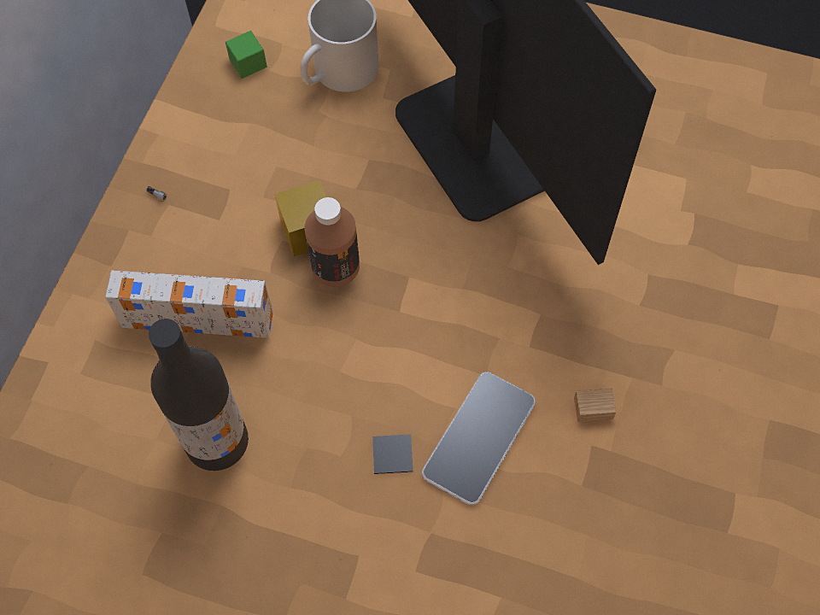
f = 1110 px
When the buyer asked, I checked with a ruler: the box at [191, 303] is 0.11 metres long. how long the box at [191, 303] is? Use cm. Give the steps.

Actual size ≈ 11.0 cm, as given
There's nothing to calculate: the length is 11.0 cm.
